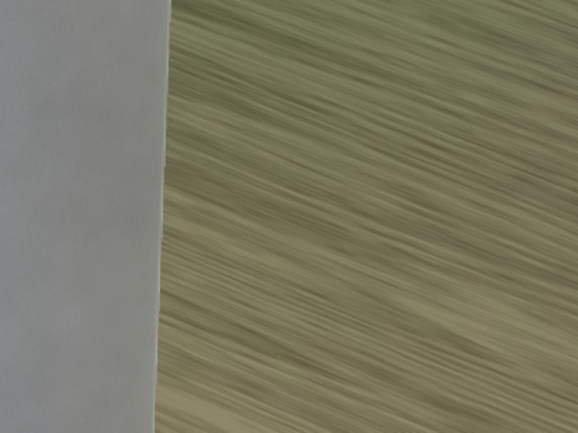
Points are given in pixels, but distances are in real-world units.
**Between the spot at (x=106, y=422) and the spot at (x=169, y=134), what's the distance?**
254.1cm

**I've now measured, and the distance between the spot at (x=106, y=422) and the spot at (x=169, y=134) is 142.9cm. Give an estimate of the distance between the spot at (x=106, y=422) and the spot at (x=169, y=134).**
142.9cm

